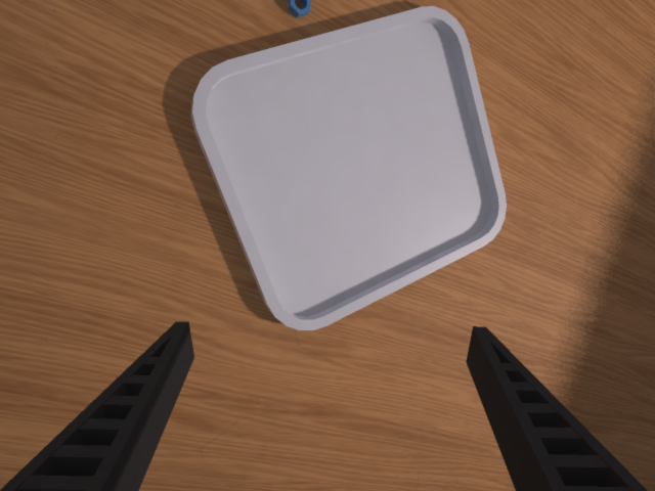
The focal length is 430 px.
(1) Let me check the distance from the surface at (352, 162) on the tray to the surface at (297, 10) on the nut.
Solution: 3.9 in
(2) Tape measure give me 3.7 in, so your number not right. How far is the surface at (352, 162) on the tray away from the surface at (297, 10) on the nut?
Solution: 3.7 in
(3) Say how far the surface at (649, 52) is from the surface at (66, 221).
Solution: 18.4 in
